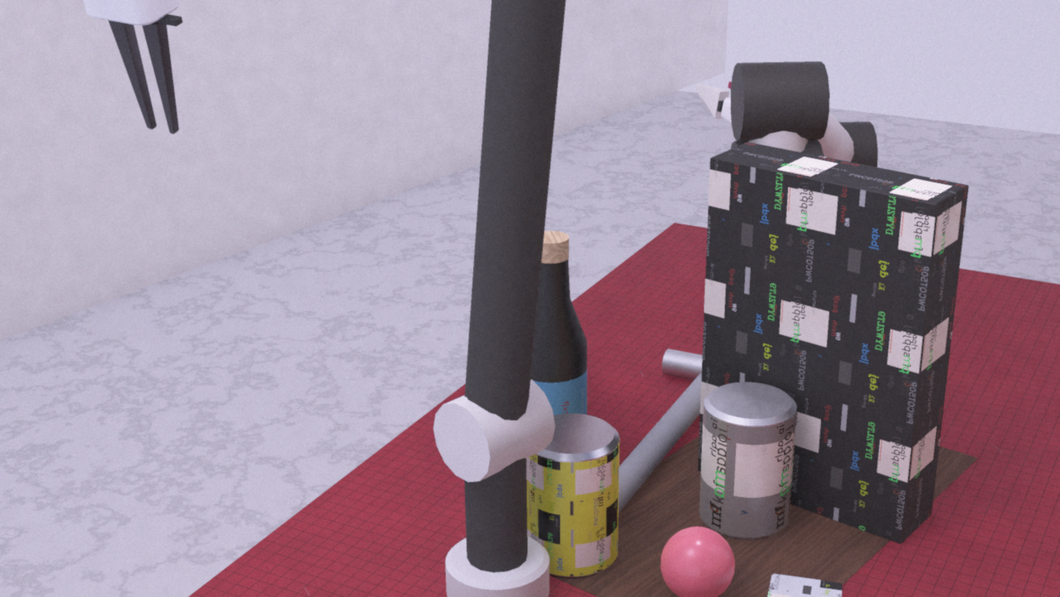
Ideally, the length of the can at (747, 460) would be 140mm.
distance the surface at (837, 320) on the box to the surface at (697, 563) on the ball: 225mm.
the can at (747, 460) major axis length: 126mm.
